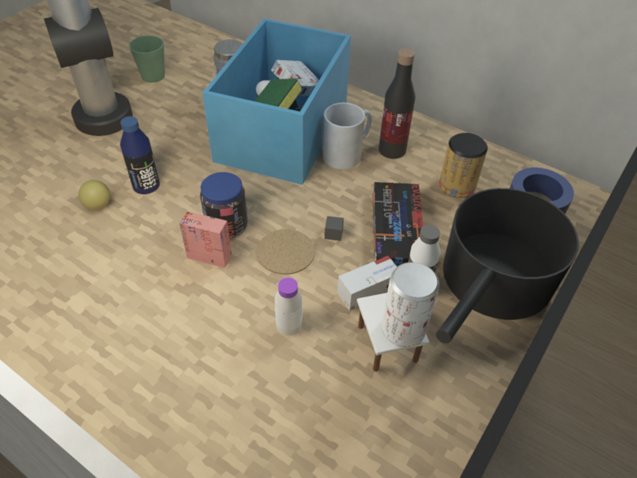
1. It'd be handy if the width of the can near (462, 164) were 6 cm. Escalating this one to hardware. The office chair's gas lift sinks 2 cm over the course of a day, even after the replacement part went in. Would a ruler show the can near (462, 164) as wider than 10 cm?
No.
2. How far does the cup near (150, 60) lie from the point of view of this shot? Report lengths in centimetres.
I'd say 136 cm.
